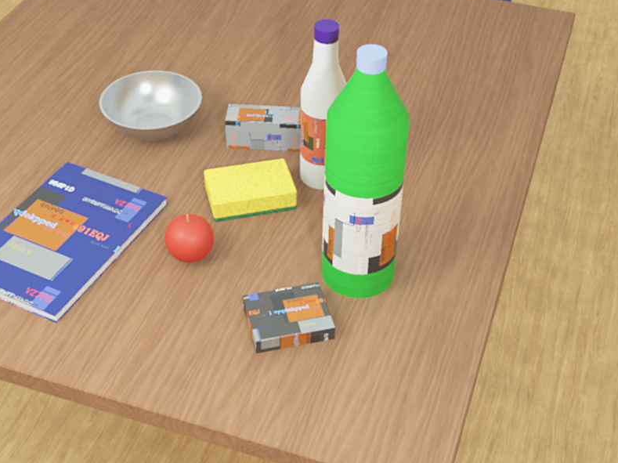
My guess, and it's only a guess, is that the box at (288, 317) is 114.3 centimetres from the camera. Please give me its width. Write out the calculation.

Distance ≈ 111.3 cm
Edges: (248, 324), (328, 309)
Span in pixels = √((328 − 248)² + (324 − 309)²) = 81 px
Focal length ≈ 980 px
Real span = distance × span in pixels / focal length = 111.3 × 81 / 980 = 9.2 cm
